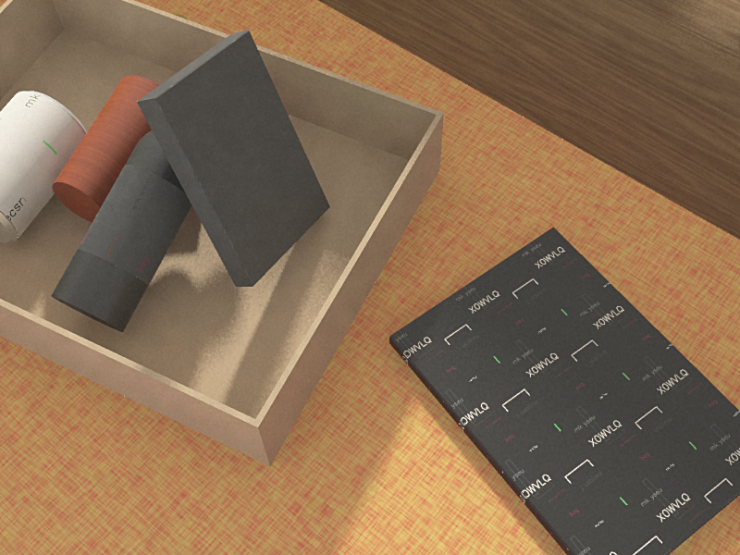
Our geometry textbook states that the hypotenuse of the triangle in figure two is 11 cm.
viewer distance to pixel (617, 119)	110.1 cm
